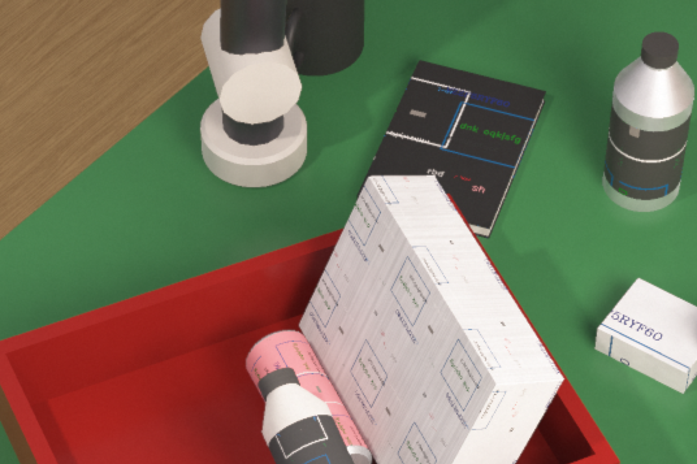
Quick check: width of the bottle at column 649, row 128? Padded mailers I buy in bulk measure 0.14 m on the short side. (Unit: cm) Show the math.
Distance from the camera ≈ 205.2 cm
Endpoints: (610, 116), (689, 126)
Apparent size = √((689 - 610)² + (126 - 116)²) = 80 px
Focal length ≈ 2470 px
Real size = distance from the camera × apparent size / focal length = 205.2 × 80 / 2470 = 6.6 cm
